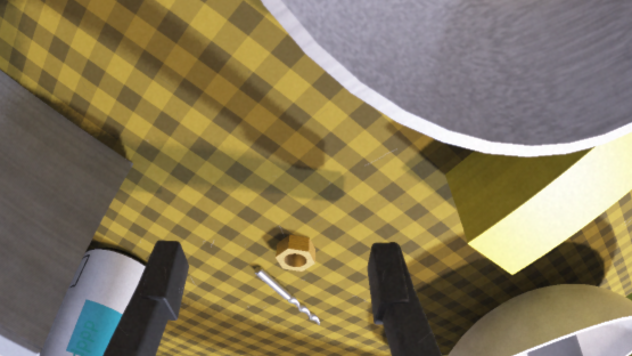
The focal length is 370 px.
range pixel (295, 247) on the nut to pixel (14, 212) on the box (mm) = 115
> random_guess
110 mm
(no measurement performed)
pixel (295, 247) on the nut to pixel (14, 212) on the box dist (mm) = 115
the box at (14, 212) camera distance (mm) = 93
